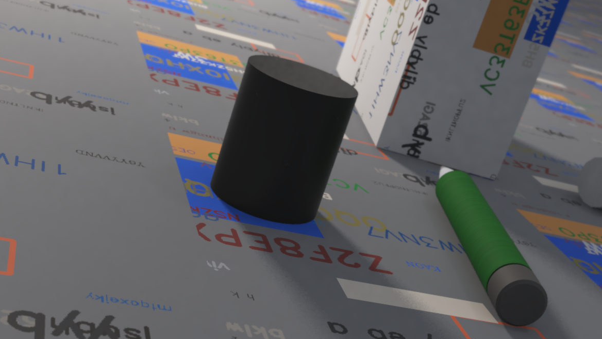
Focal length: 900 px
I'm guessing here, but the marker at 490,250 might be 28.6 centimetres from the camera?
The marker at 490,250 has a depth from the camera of 29.7 centimetres.
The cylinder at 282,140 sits 28.7 centimetres from the camera.
